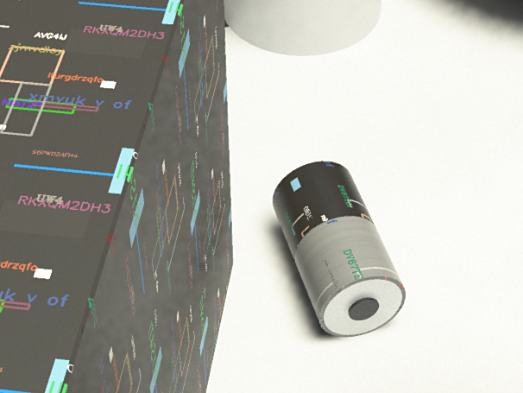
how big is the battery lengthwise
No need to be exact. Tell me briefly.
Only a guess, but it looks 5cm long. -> Probably 7cm.
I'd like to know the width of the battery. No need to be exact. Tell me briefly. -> I'd say 3cm.
